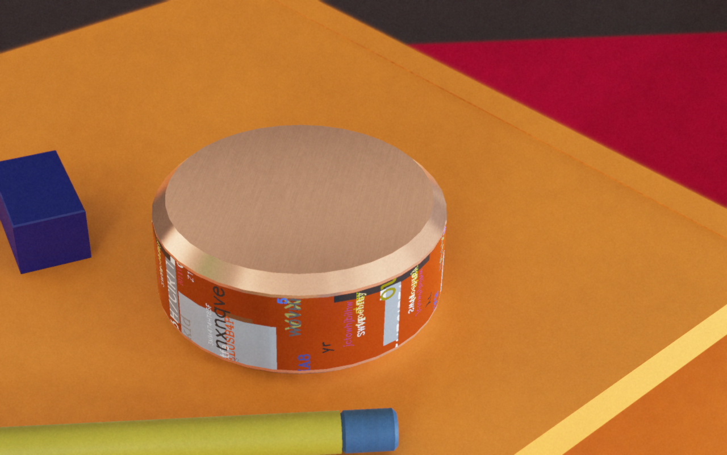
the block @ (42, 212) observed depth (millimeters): 359
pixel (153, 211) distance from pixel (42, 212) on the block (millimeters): 43
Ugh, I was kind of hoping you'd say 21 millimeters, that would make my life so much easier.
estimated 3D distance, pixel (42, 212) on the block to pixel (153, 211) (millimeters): 43
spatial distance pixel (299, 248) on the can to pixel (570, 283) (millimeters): 95
